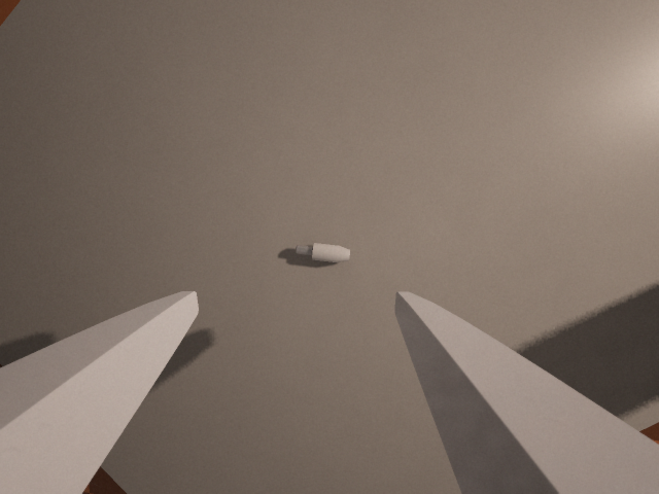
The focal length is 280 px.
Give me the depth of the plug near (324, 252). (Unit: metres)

0.165 metres.

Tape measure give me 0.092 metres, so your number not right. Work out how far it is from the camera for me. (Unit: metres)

0.092 metres.

